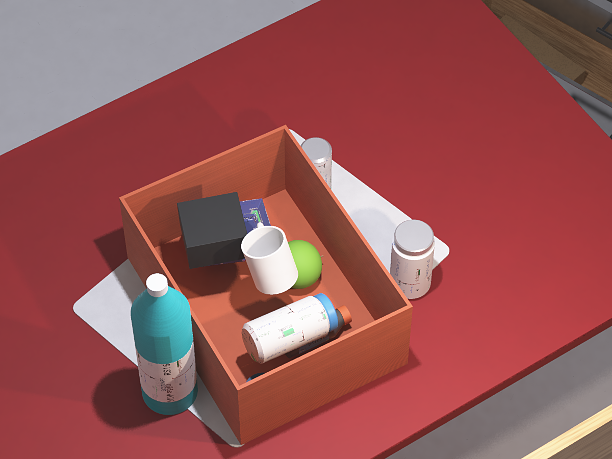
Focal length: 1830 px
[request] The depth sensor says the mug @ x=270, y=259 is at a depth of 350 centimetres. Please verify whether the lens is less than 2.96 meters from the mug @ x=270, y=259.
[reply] no
